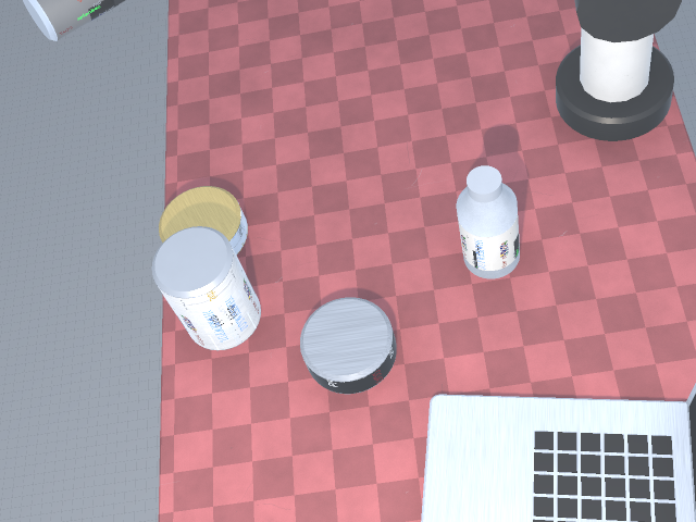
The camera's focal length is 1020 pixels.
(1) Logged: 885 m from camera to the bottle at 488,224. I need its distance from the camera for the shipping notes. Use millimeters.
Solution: Roughly 885 millimetres. The 885 m figure must have the wrong number or unit.
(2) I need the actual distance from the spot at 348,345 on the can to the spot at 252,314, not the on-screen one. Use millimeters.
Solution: 104 millimetres
